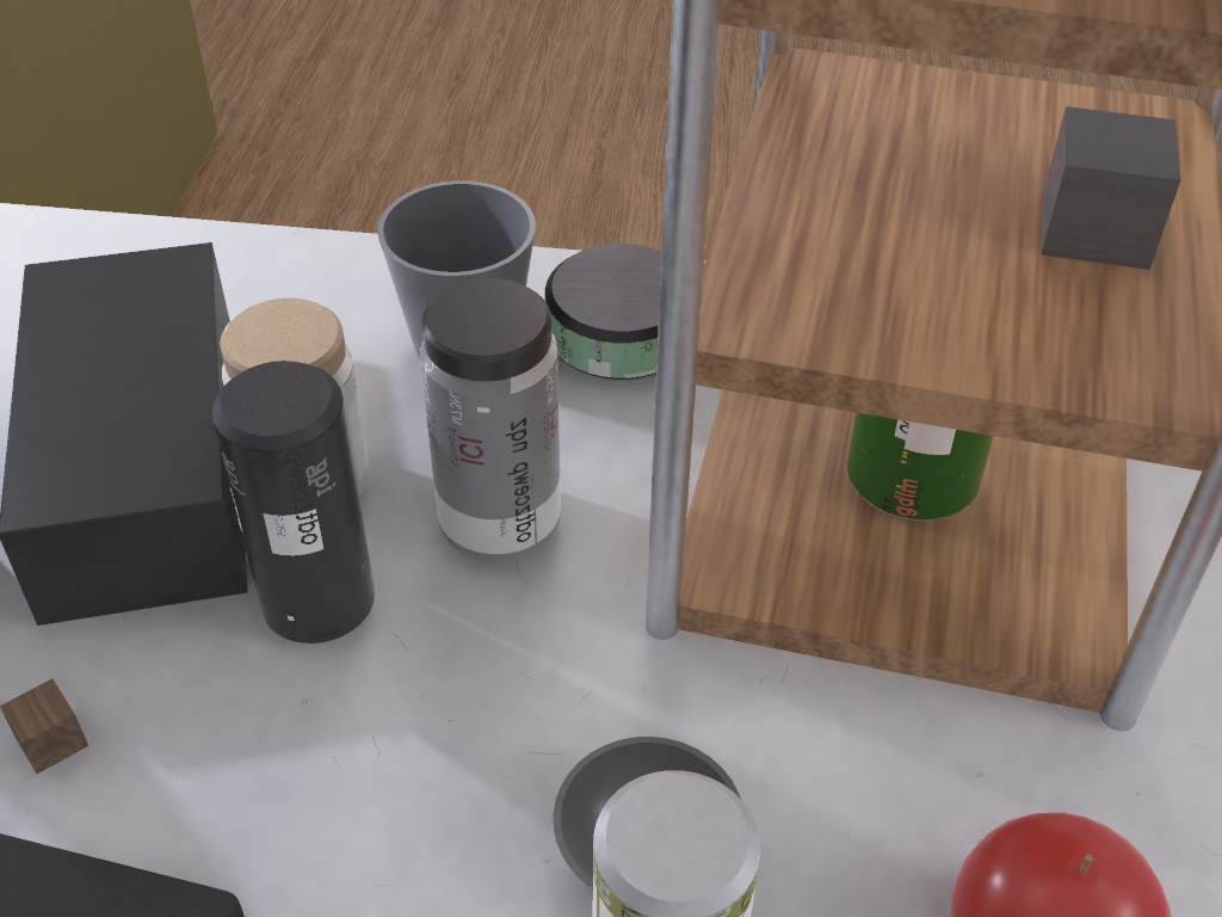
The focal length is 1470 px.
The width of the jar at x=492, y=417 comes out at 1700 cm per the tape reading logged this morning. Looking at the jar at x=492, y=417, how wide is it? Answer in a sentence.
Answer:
1700 cm can't be right. It looks like about 5.8 cm.
